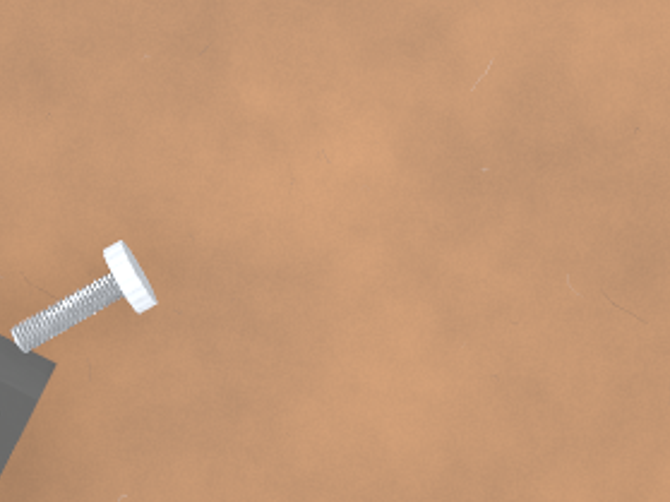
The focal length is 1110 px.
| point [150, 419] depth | 301mm |
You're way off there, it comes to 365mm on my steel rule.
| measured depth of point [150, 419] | 365mm |
